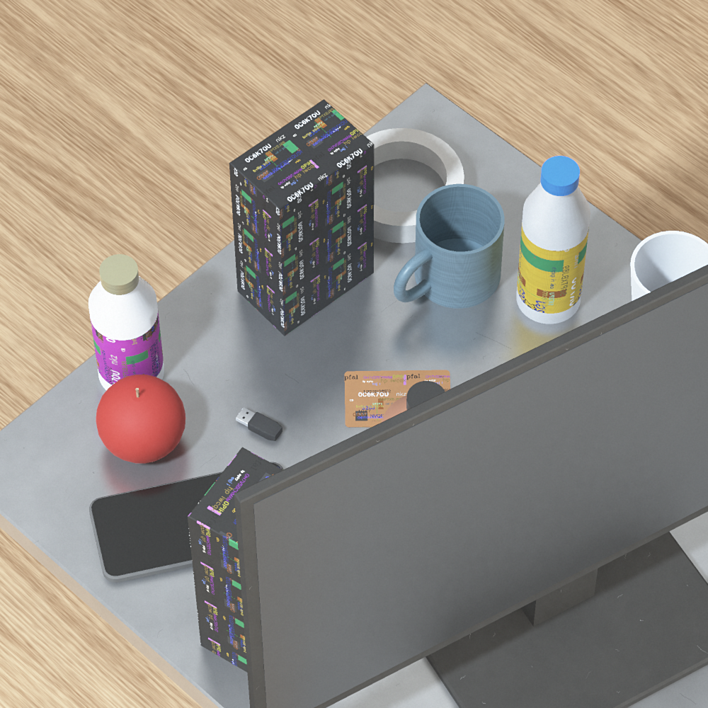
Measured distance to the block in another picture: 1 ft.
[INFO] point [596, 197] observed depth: 10.7 ft
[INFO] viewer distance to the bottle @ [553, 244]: 7.2 ft
